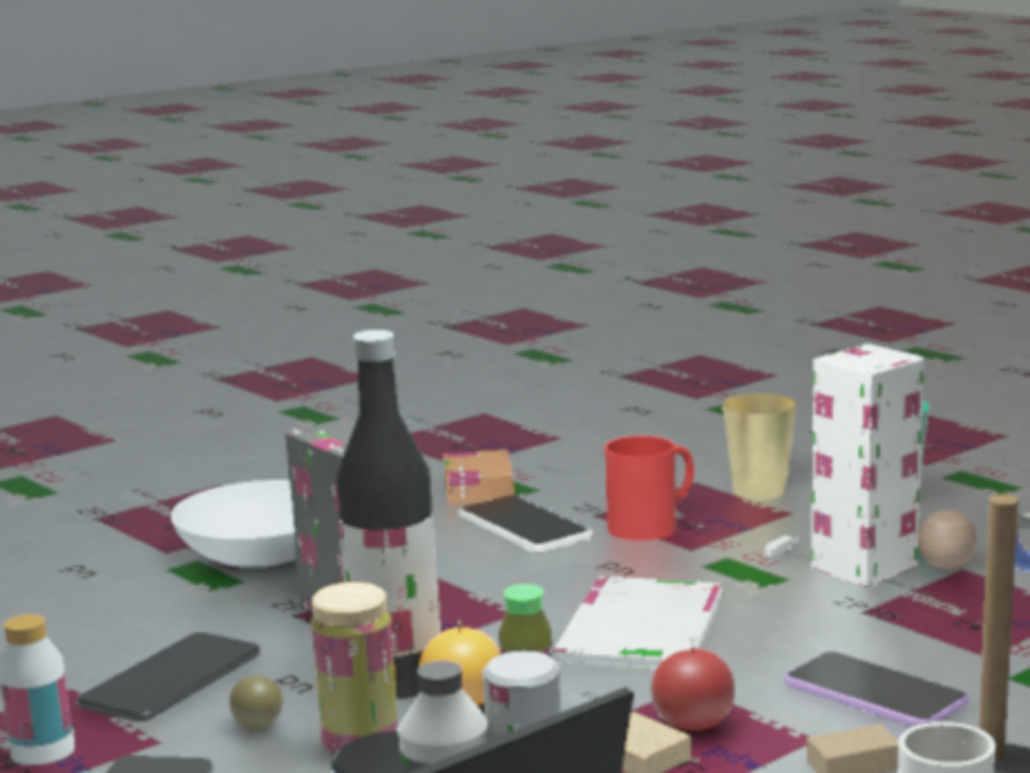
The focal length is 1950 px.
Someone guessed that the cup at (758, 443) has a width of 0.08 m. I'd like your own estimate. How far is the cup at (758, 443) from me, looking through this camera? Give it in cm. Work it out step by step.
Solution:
True size ~ 6.3 cm
Edge pixels: (729, 446), (789, 446)
Size in pixels = 789 - 729 = 60 px
Distance = focal length * true size / size in pixels = 1950 * 6.3 / 60 = 204.8 cm
